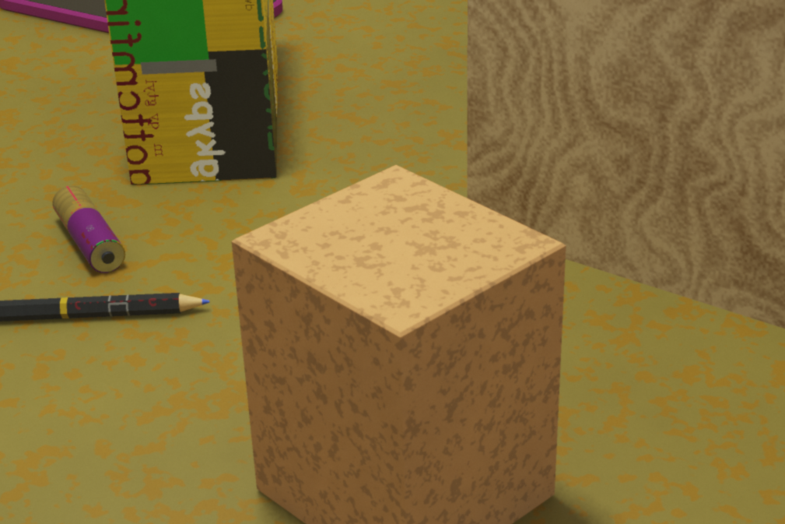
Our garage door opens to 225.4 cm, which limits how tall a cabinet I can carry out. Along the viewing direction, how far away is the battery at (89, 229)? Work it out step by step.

Actual size ≈ 1.4 cm
Edge pixels: (73, 239), (103, 219)
Size in pixels = √((103 - 73)² + (239 - 219)²) = 36 px
Focal length ≈ 1480 px
Distance = focal length × actual size / size in pixels = 1480 × 1.4 / 36 = 57.6 cm
